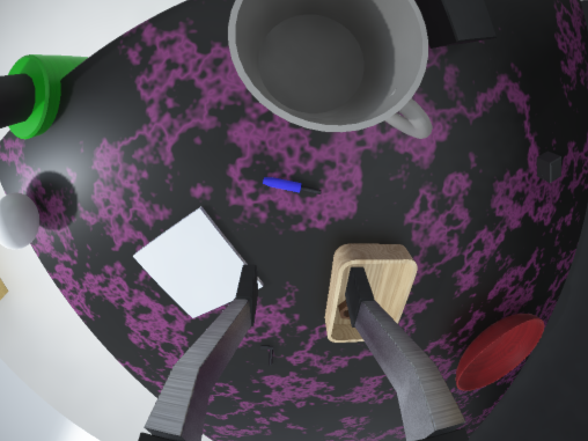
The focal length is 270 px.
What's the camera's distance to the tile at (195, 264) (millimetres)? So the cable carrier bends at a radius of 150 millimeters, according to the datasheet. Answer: 253
